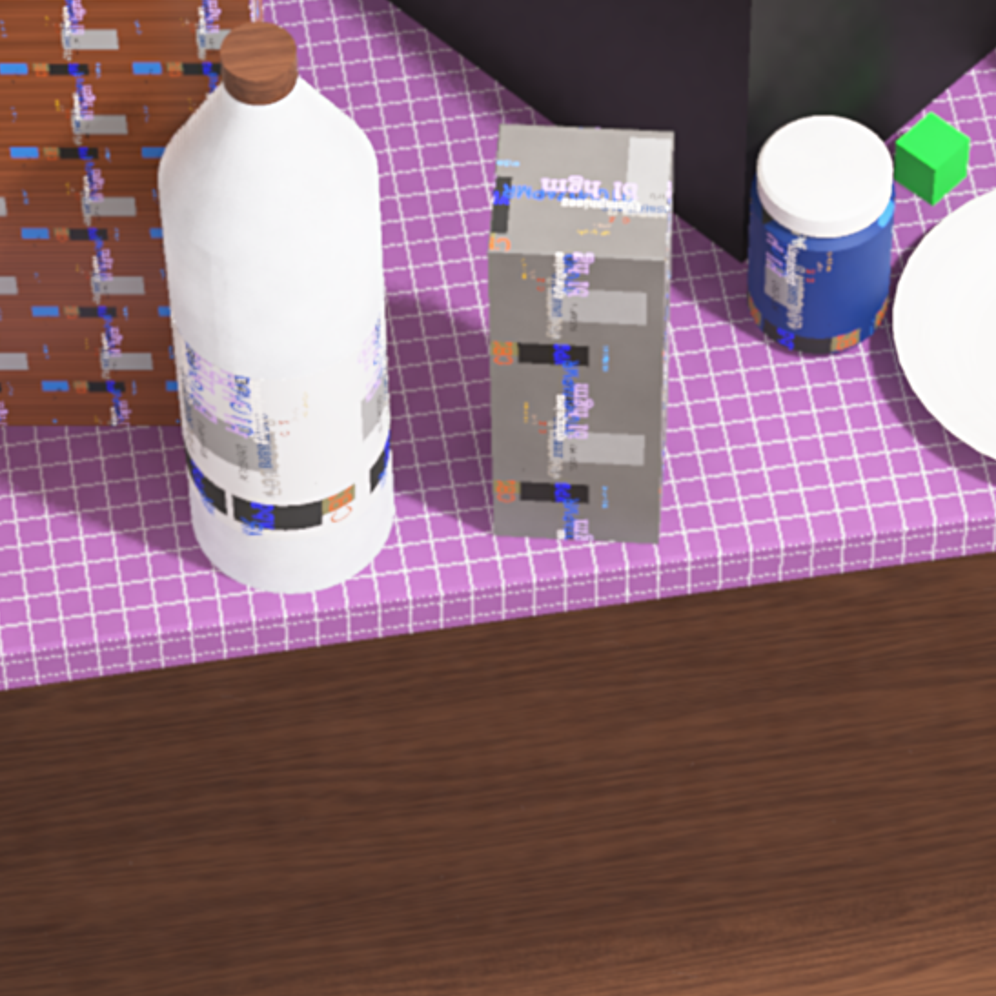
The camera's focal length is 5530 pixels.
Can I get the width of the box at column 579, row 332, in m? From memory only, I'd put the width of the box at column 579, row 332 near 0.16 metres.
~0.07 metres.
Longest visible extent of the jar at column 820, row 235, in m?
~0.11 metres.
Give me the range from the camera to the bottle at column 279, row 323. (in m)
~2.23 metres.
